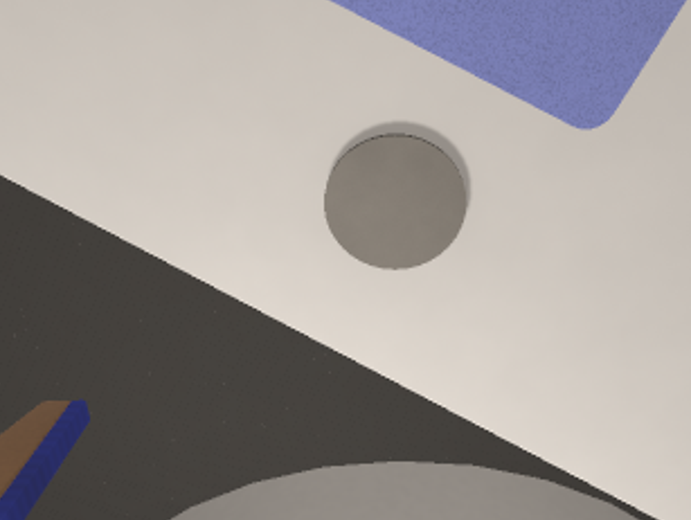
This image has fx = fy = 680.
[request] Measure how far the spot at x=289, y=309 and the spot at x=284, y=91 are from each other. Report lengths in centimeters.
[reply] They're about 14 cm apart.
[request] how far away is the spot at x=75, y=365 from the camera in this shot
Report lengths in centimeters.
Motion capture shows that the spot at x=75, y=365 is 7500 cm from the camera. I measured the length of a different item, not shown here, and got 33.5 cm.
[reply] 7500 cm can't be right. It looks like about 125 cm.
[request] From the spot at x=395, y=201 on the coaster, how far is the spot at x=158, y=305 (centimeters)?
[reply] I get 86.5 cm.
